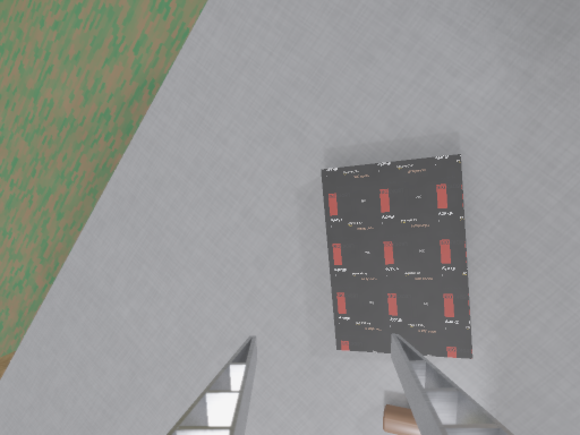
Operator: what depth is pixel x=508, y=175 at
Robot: 0.359 m
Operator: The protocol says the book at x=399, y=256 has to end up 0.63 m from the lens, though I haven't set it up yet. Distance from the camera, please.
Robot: 0.379 m
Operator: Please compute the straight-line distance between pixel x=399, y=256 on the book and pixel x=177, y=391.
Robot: 0.369 m
